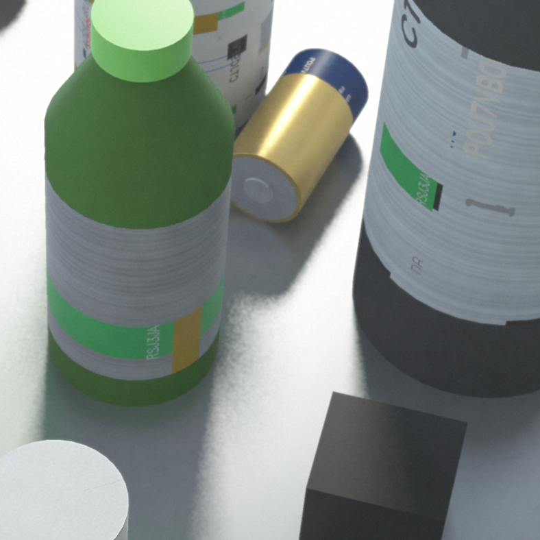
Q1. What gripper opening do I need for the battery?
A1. 32 millimeters

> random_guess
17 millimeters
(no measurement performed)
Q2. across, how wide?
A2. 32 millimeters

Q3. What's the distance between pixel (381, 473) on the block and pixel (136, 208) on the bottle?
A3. 110 millimeters

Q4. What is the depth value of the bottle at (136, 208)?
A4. 658 millimeters

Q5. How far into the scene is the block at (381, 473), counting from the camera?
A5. 667 millimeters

